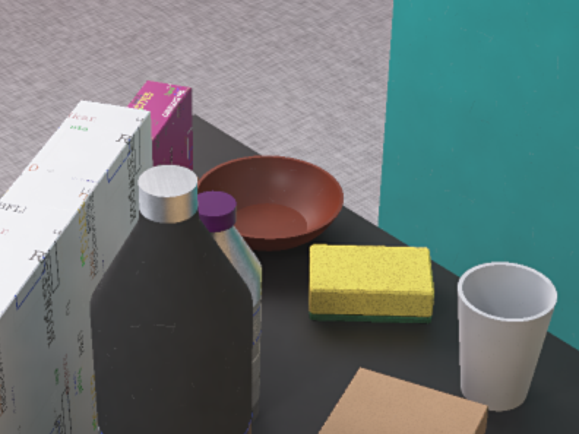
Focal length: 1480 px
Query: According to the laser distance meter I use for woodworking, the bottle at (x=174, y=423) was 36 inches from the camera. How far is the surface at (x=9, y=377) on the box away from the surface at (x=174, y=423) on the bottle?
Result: 5 inches.
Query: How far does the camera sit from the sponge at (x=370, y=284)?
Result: 52.7 inches.
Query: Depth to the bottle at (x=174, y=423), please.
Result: 36 inches.
